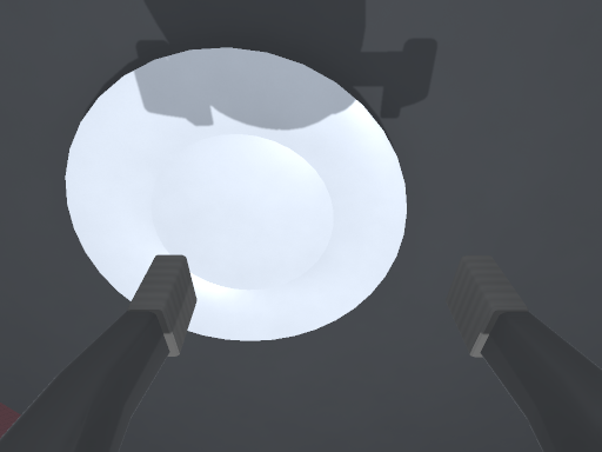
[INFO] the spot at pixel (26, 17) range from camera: 0.166 meters
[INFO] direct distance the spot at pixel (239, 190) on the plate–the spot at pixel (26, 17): 0.133 meters
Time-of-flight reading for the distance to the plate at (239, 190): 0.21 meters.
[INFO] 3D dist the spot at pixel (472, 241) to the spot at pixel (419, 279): 0.046 meters
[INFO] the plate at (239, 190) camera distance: 0.21 meters
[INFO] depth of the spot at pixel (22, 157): 0.2 meters
